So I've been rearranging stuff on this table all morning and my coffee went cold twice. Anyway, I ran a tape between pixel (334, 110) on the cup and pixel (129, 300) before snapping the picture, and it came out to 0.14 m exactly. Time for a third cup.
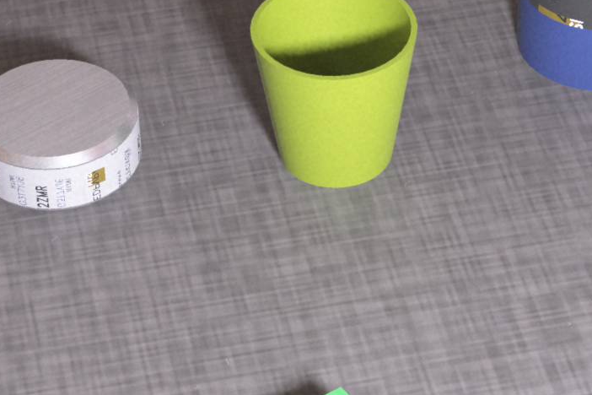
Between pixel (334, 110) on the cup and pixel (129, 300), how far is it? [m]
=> 0.14 m
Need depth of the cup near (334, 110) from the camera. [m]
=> 1.34 m
